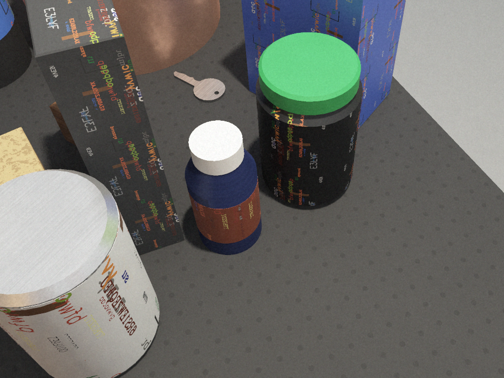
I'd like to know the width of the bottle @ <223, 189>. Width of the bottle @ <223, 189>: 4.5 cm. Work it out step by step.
True size = 4.5 cm (given)
Answer: 4.5 cm
